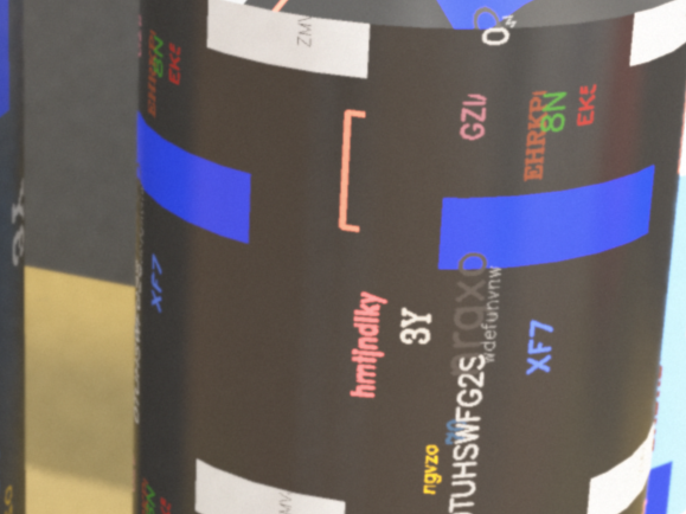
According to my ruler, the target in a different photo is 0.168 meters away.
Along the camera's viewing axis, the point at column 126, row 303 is 0.449 meters out.
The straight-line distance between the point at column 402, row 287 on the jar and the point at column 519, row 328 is 0.014 meters.
